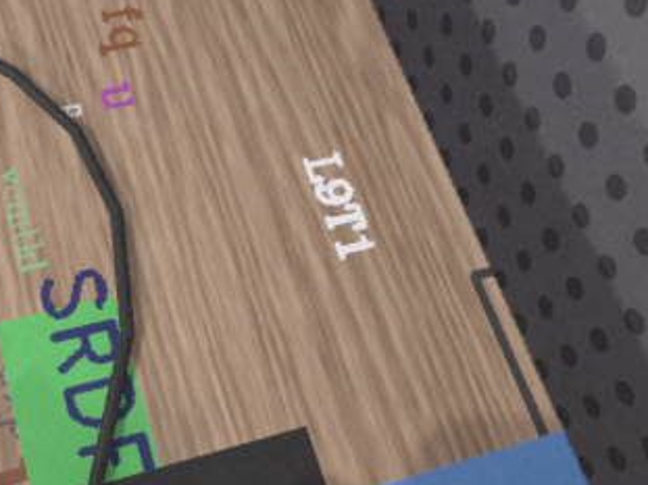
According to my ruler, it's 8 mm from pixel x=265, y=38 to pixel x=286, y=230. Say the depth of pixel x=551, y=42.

~47 cm

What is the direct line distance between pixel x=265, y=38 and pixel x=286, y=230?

Roughly 8 cm. The 8 mm figure must have the wrong number or unit.

